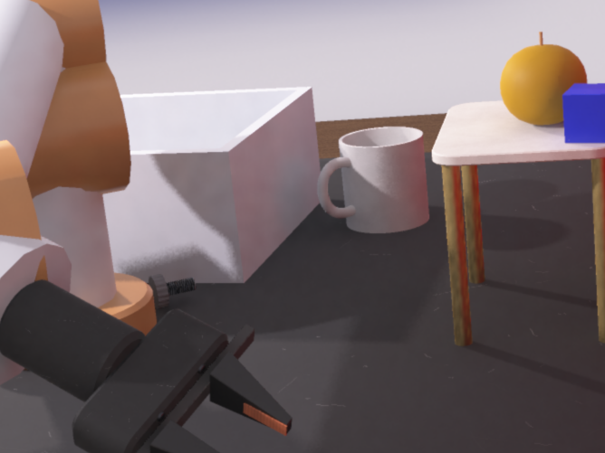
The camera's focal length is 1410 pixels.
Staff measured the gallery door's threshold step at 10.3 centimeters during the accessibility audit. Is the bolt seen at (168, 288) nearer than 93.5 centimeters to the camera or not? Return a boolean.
false
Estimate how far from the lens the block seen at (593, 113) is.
~98.3 centimeters
